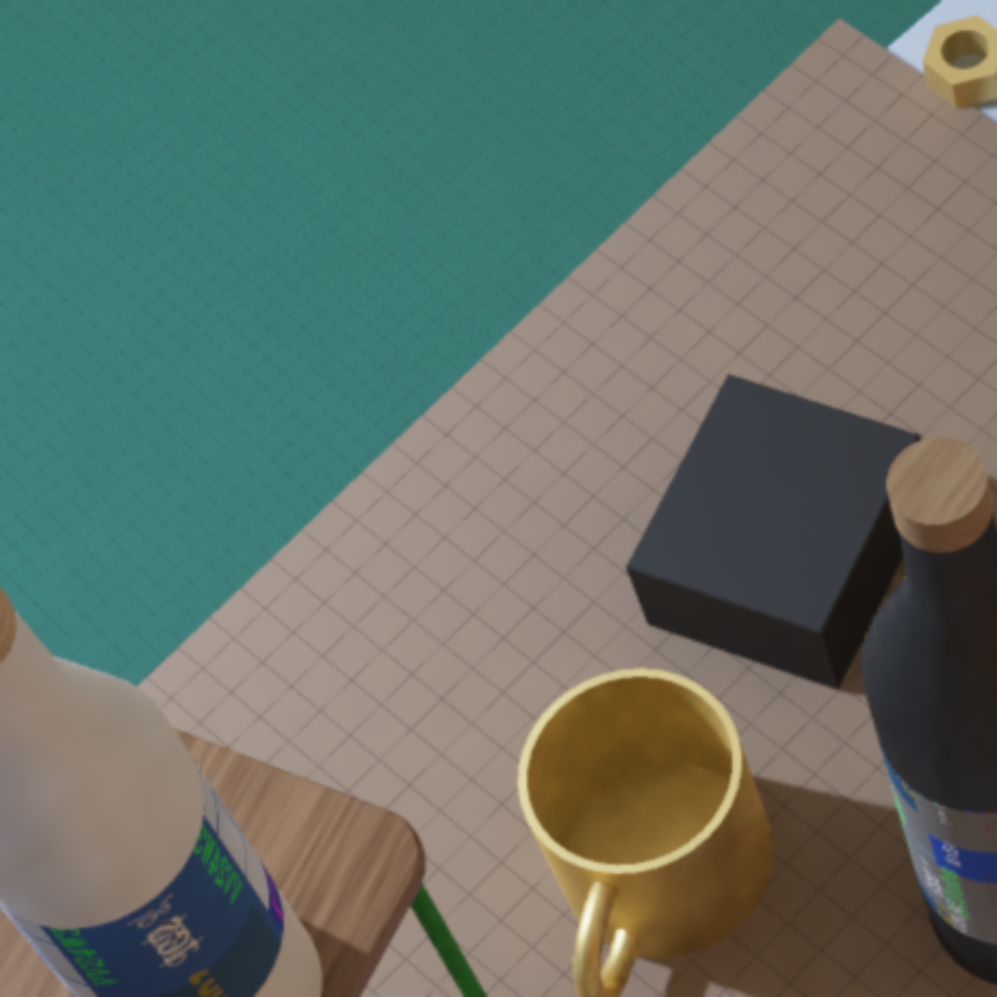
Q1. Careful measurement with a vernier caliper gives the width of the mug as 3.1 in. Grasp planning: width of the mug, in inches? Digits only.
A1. 3.1

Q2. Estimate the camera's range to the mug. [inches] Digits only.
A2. 54.1

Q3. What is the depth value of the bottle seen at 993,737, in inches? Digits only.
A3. 45.6

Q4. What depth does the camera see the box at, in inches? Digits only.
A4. 54.1

